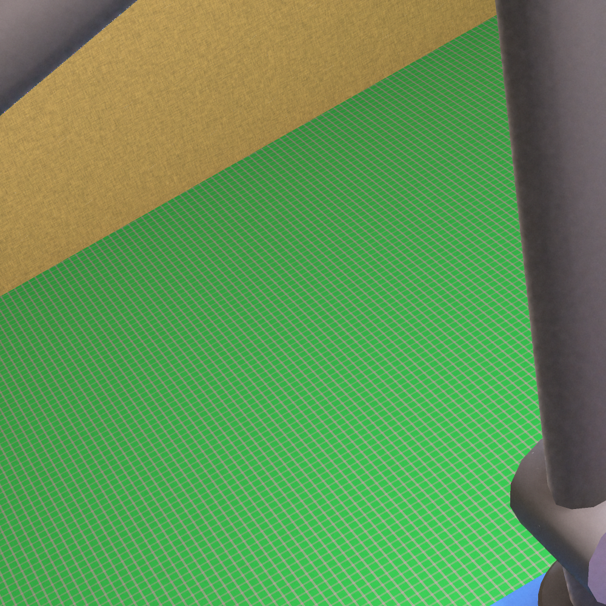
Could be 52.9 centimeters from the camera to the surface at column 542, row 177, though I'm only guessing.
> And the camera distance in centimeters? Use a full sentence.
The camera is separated from the surface at column 542, row 177 by 98.9 centimetres.
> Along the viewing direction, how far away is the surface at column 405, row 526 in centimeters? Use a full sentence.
The depth of the surface at column 405, row 526 is 261.4 centimetres.
